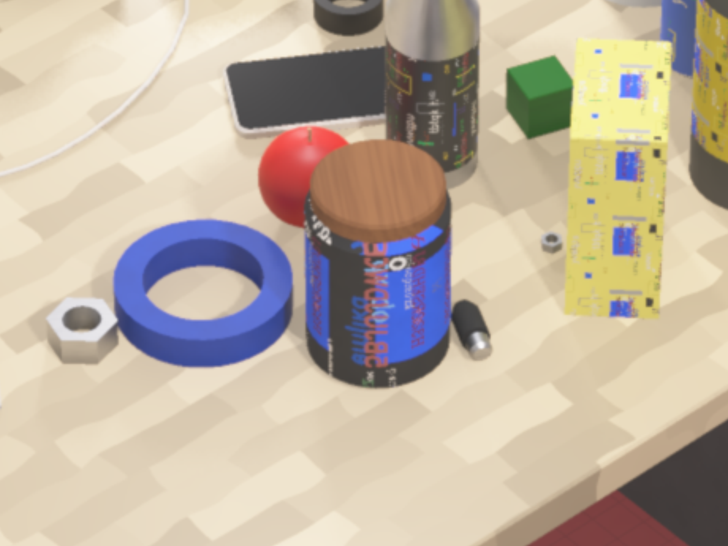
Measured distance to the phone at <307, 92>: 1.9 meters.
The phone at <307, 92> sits 1.9 meters from the camera.
